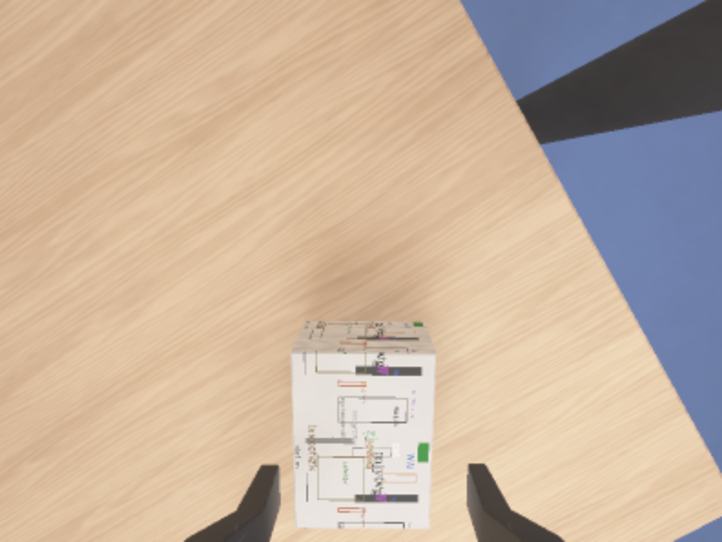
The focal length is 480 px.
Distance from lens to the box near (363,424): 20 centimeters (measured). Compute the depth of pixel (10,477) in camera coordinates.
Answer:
26 centimeters
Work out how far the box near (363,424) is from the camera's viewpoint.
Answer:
20 centimeters
